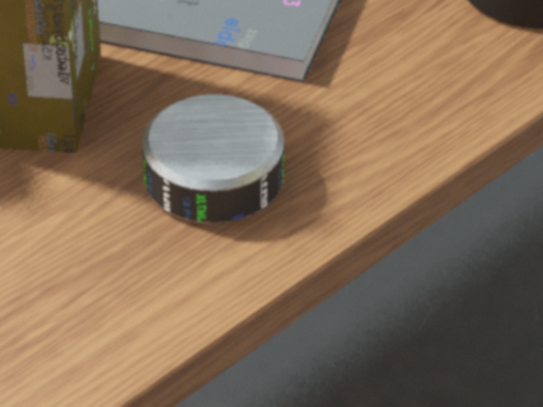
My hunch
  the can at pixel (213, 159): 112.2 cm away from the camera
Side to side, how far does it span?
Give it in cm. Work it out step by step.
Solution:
Distance from the camera ~ 117.3 cm
Edge pixels: (143, 158), (282, 158)
Apparent span = 282 - 143 = 139 px
Focal length ~ 1980 px
Real span = distance from the camera * apparent span / focal length = 117.3 * 139 / 1980 = 8.2 cm
